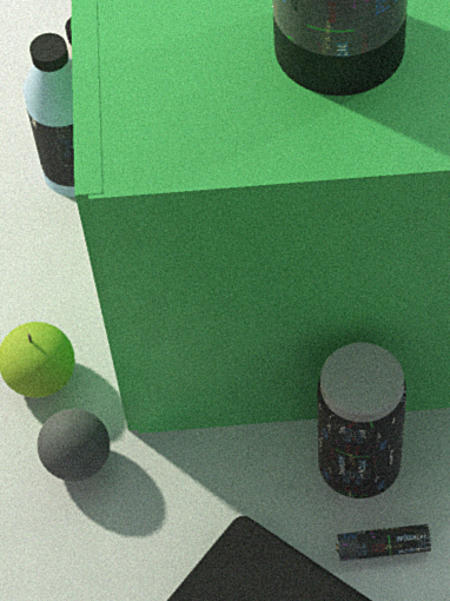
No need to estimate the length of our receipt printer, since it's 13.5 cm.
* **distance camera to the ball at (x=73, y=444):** 128.1 cm
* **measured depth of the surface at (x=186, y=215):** 109.3 cm
